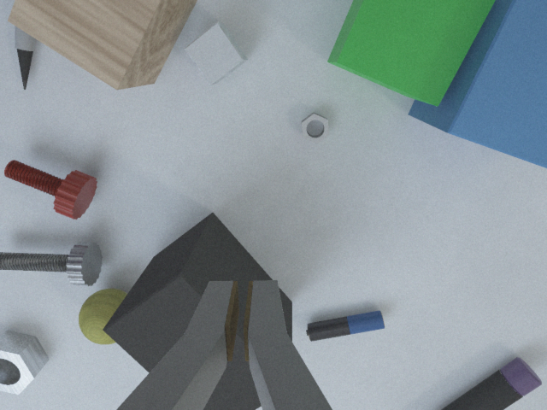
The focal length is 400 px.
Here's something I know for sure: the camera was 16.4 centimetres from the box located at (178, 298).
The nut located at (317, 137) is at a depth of 20.3 centimetres.
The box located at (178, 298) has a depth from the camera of 16.4 centimetres.
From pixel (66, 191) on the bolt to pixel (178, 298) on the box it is 8.7 centimetres.
